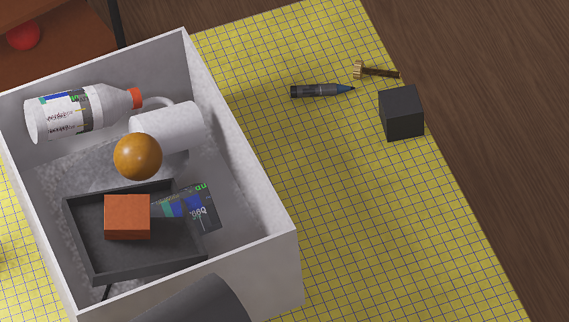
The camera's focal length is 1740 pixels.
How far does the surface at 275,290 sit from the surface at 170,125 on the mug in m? ~0.28 meters
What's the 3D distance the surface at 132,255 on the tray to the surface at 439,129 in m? Estimated: 1.43 meters.
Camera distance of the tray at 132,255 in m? The tray at 132,255 sits about 2.27 meters away.
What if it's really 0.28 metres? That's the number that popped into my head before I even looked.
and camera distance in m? Roughly 2.27 meters.
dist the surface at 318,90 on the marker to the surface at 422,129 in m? Close to 0.17 meters.
